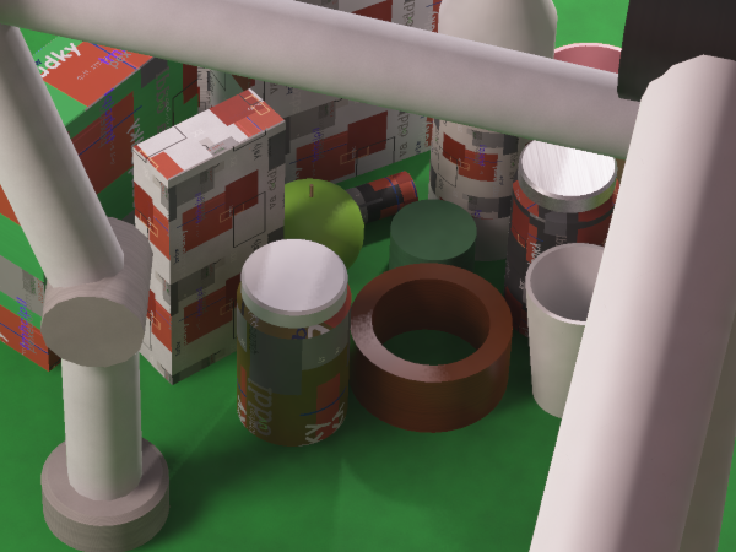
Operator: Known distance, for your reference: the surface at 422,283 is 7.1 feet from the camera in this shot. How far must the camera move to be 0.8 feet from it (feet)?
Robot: 6.3 feet
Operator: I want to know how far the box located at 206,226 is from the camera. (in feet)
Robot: 6.8 feet
